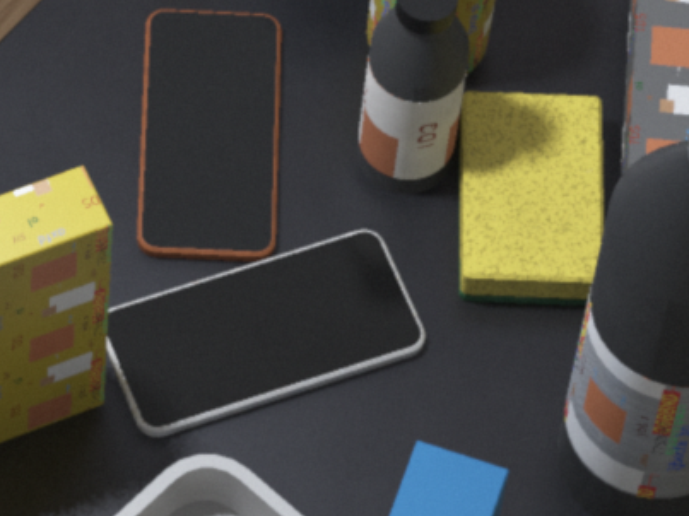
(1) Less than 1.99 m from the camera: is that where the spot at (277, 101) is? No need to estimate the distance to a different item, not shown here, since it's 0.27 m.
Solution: No
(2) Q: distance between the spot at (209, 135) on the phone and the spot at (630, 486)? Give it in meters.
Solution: About 0.3 m
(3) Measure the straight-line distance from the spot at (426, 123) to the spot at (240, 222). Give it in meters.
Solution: About 0.11 m
